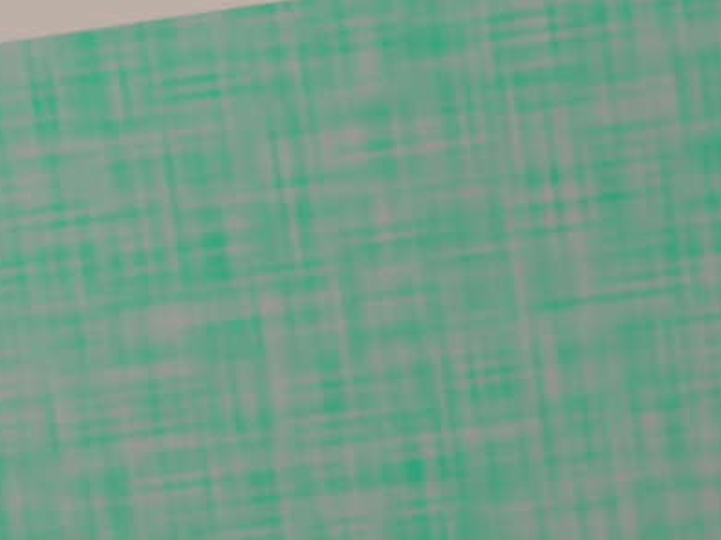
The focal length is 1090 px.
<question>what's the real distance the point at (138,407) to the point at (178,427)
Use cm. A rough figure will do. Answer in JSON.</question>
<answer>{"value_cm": 1}</answer>
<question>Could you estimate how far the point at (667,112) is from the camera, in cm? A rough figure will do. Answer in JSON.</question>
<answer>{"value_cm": 27}</answer>
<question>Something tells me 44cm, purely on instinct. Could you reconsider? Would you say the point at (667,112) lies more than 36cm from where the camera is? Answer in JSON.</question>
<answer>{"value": false}</answer>
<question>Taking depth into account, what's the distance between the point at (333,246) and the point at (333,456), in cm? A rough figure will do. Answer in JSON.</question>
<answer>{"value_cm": 5}</answer>
